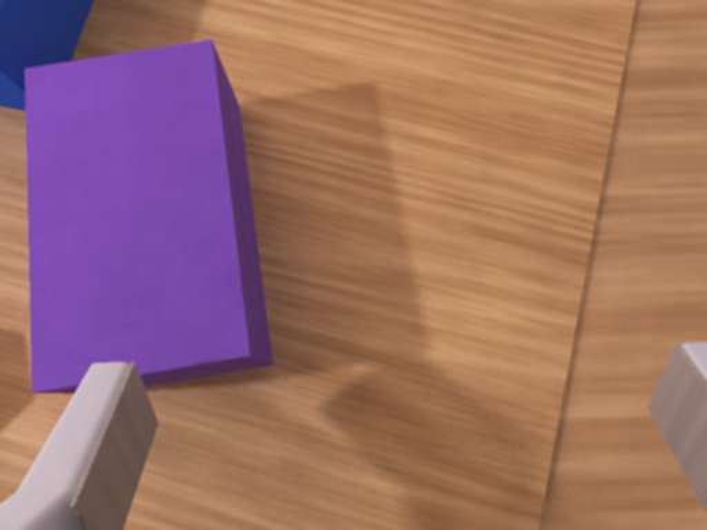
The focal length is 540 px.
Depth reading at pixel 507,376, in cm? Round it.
Its depth is about 15 cm.
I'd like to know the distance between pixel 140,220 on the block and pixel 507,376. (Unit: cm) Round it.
Roughly 10 cm.
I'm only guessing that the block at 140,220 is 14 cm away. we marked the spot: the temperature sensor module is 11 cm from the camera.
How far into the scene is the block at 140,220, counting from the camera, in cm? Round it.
The block at 140,220 sits about 13 cm away.
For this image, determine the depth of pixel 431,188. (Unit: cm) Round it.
It's 16 cm away.
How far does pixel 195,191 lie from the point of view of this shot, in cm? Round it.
Roughly 13 cm.
